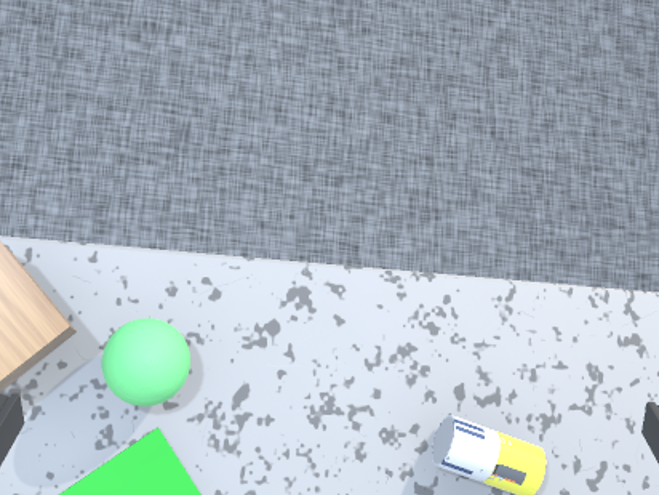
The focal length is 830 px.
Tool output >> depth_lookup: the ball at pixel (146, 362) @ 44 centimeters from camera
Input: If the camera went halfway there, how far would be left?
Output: 22 centimeters.
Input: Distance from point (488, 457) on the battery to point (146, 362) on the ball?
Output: Around 20.6 centimeters.
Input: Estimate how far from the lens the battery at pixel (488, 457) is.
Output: Around 49.3 centimeters.
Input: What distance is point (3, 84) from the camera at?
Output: Around 142.9 centimeters.
